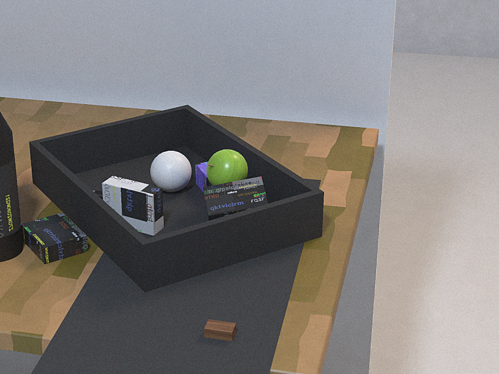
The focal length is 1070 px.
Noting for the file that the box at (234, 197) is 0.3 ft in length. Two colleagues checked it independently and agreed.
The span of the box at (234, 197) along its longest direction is 0.3 ft.
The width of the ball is 0.2 ft.
